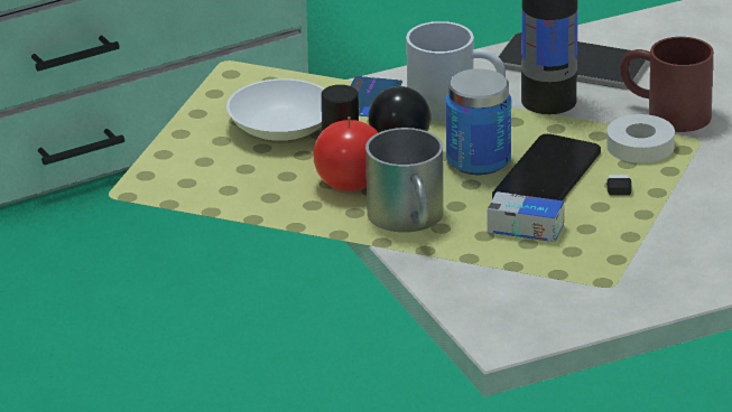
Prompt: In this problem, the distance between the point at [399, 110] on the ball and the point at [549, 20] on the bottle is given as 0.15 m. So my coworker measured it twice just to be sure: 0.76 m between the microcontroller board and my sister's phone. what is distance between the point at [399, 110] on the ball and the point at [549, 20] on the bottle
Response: You said it's 0.15 m.

